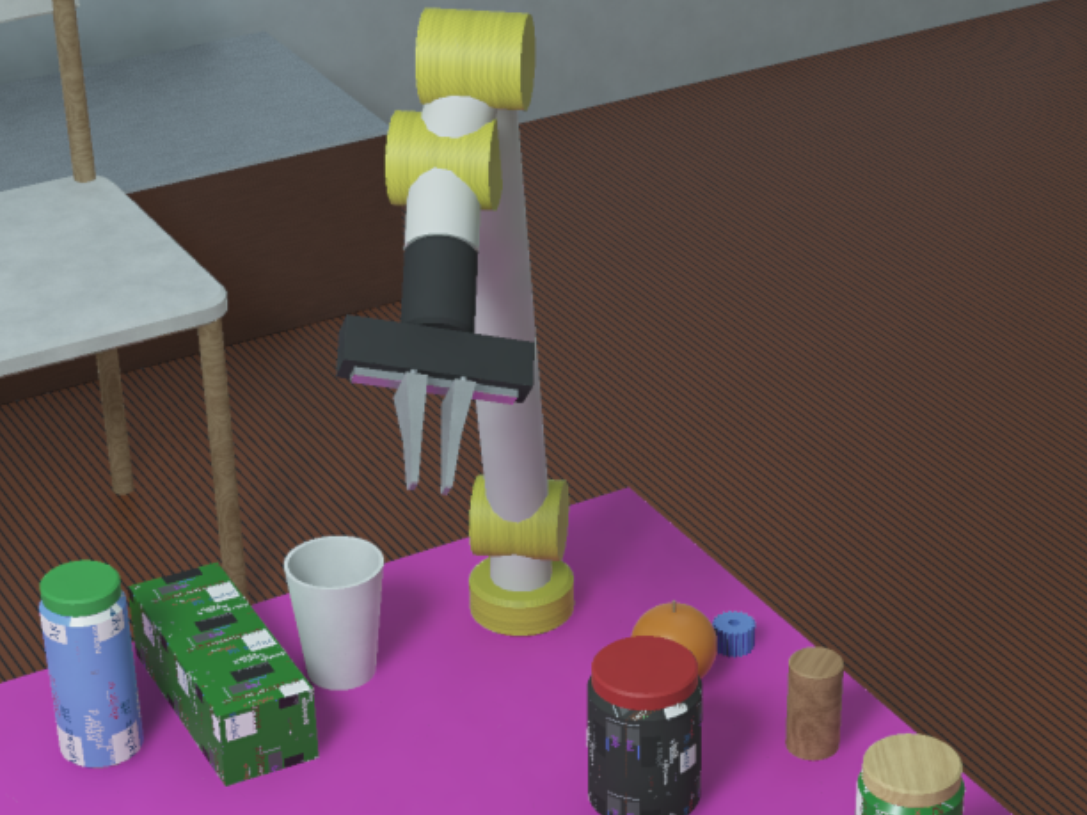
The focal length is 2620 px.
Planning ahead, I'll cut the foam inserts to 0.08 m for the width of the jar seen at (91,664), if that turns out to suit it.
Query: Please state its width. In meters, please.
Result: 0.06 m
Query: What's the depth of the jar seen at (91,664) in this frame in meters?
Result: 1.92 m
